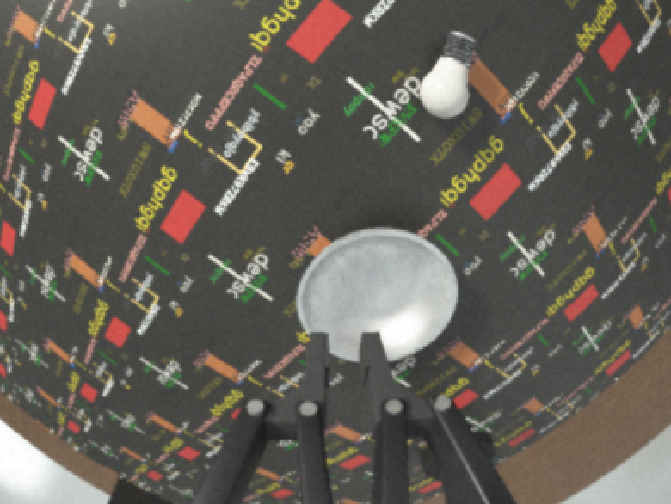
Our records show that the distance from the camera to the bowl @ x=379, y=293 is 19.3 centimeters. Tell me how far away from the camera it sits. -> 19.3 centimeters.
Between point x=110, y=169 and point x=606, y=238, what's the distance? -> About 30.9 centimeters.
